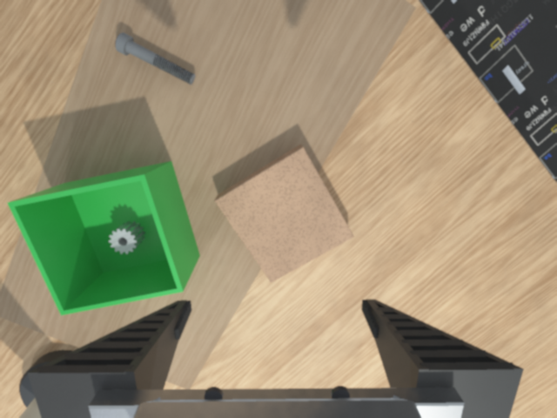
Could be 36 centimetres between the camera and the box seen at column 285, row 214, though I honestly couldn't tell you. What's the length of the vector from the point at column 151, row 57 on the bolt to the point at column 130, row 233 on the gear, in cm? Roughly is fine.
15
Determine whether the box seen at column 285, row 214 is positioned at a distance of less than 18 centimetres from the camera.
no
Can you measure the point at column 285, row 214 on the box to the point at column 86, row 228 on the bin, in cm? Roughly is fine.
20
